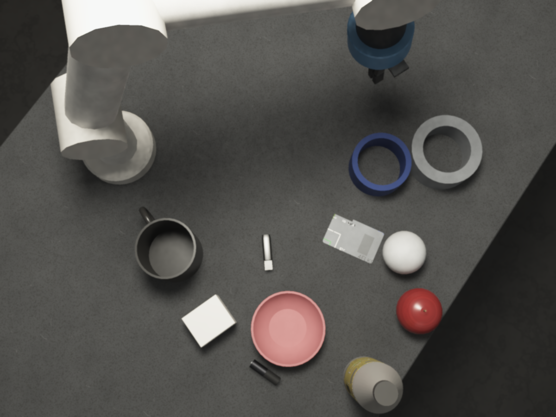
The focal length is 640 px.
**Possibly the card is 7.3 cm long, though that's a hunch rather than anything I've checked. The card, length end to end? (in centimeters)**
8.5 centimeters.

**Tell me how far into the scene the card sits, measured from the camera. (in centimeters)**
102.3 centimeters.

